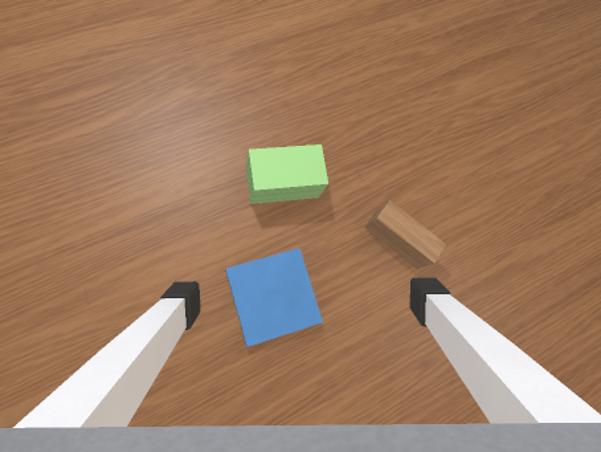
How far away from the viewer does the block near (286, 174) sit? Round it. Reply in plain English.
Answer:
It's about 39 cm away.
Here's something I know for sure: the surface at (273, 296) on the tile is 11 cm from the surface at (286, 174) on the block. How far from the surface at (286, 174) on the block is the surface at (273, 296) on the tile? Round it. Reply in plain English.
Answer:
From what you told me, 11 cm.
